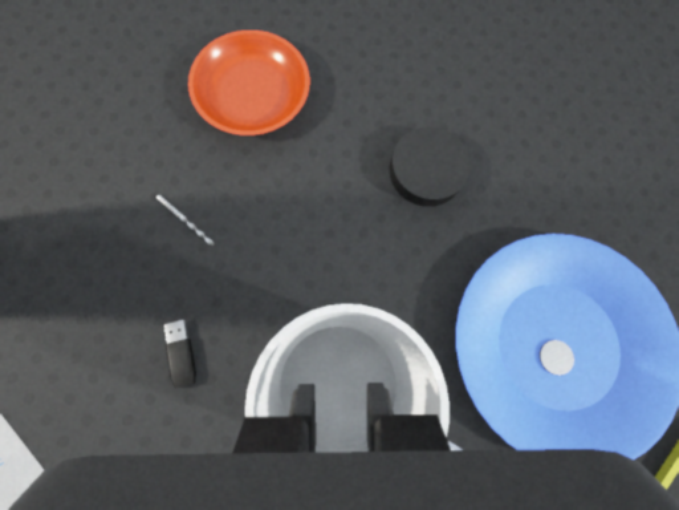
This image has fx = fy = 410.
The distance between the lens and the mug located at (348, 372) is 9.9 in.
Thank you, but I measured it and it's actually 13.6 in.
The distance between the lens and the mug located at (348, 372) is 13.6 in.
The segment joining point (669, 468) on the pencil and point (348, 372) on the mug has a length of 10.8 in.
